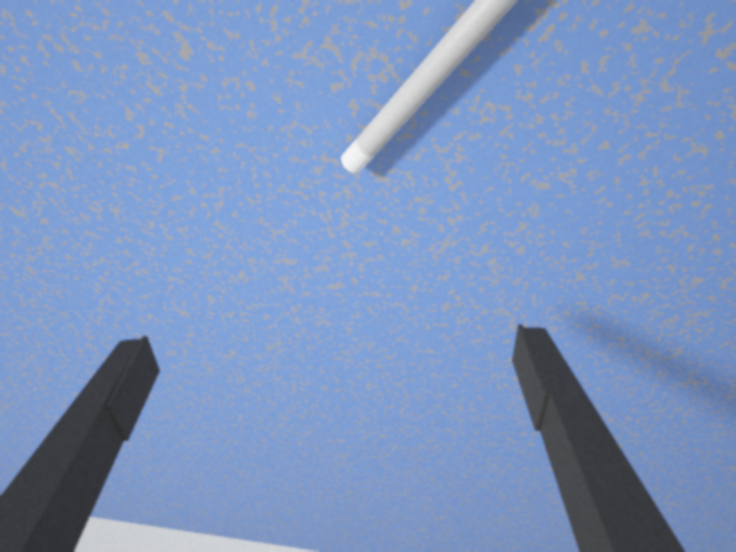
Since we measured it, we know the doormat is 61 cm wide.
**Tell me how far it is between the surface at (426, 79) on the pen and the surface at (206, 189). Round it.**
~10 cm

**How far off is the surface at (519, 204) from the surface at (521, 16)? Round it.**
~7 cm

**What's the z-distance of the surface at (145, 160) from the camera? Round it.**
~20 cm

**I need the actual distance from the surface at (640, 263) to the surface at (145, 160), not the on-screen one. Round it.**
~21 cm

